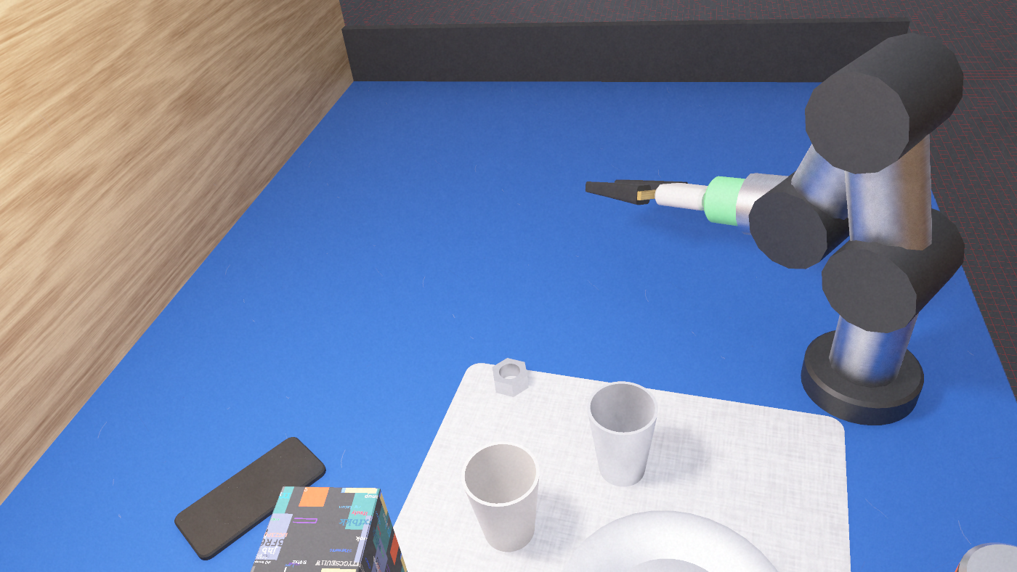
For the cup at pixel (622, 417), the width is 2.3 inches.
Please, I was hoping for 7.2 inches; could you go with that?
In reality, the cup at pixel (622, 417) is 2.3 inches wide.
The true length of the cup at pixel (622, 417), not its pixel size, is 4 inches.
